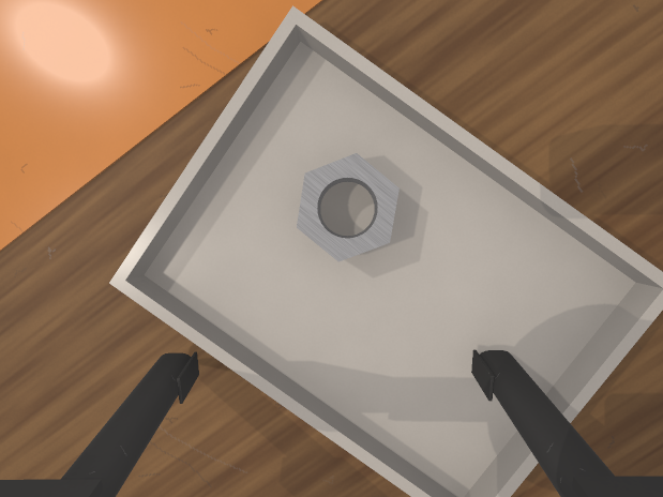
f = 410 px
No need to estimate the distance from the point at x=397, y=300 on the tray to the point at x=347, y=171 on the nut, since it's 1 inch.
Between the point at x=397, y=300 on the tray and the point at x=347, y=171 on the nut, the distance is 1 inch.
